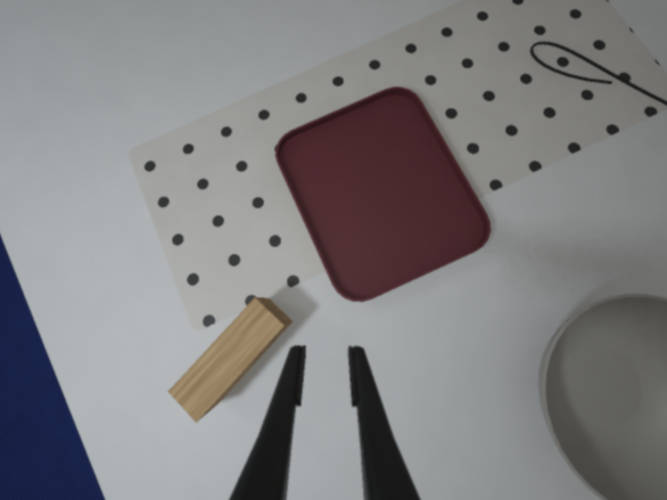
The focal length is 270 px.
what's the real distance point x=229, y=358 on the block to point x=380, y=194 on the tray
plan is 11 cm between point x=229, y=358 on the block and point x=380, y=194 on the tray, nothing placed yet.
24.3 cm
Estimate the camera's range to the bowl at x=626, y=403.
28.1 cm
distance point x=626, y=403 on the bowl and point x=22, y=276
69.9 cm
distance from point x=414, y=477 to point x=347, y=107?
42.3 cm
